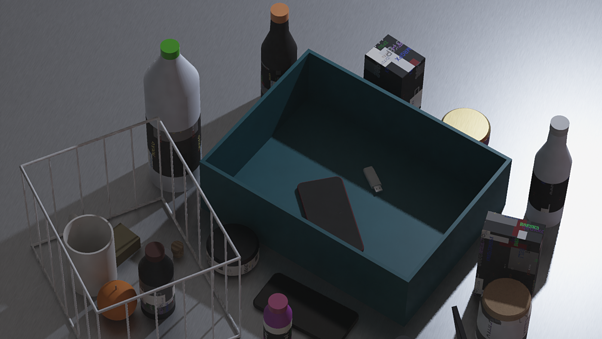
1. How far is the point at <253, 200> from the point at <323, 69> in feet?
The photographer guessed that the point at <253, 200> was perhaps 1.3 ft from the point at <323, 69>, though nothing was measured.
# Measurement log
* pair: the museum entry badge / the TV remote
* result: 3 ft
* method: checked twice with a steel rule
1 ft.
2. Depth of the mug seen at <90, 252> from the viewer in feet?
11.1 ft.
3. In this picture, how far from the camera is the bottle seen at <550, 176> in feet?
11 ft.
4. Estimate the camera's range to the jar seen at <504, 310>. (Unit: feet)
10.5 ft.
